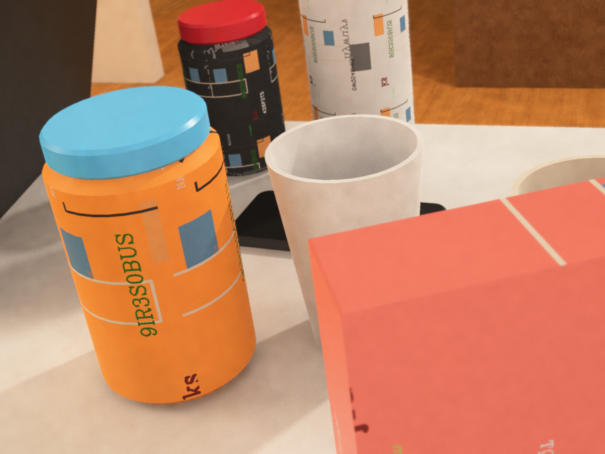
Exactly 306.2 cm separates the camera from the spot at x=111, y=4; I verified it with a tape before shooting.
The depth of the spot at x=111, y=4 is 306.2 cm.
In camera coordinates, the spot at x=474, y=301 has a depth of 21.1 cm.
